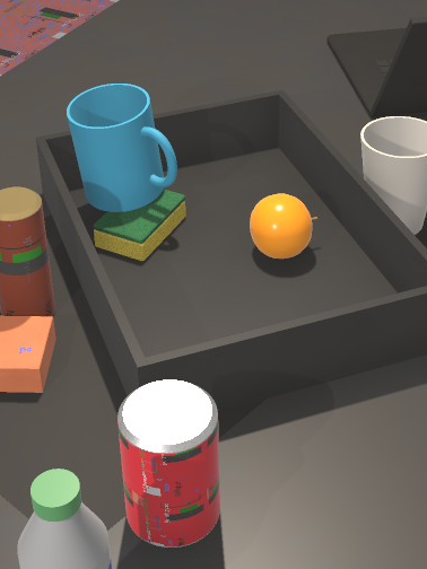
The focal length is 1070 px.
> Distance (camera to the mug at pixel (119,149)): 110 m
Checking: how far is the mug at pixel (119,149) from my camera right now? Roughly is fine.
I think there's been a mix-up: it looks like 108 cm, not 110 m.
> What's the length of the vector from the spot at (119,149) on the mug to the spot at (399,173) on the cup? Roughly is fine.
29 cm
